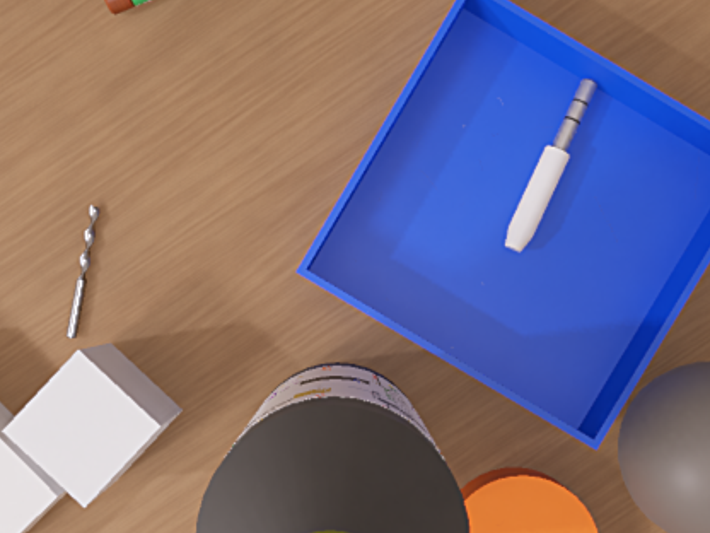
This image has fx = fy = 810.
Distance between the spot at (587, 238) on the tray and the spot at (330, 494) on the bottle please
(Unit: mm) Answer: 186 millimetres
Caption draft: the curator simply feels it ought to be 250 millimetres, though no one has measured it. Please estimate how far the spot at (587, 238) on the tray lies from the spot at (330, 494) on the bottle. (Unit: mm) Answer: 186 millimetres
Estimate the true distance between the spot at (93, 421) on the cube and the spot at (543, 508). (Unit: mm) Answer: 170 millimetres
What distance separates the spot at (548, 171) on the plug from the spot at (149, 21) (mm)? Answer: 167 millimetres
